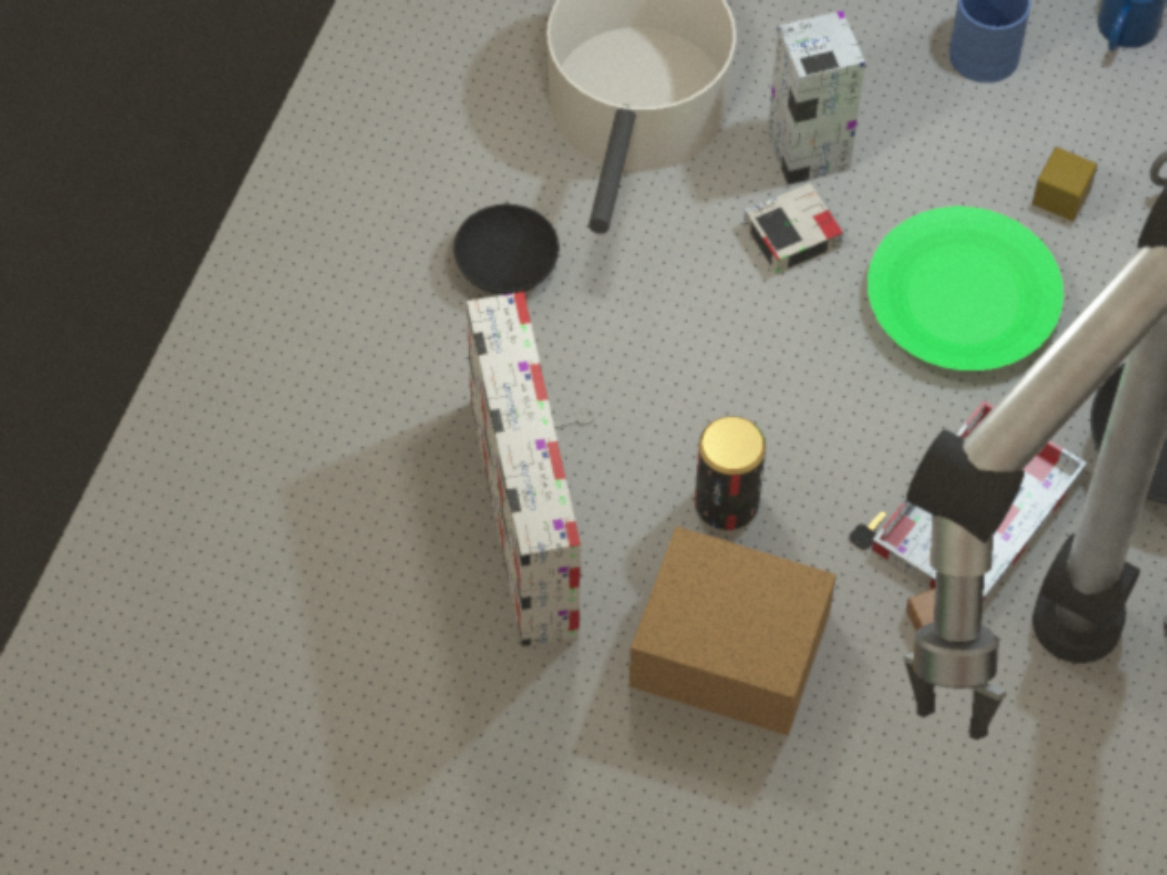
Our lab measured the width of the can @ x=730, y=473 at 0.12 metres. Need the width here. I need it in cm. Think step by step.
True span ≈ 12.0 cm, as given
No estimate is needed, so the answer is 12.0 cm.
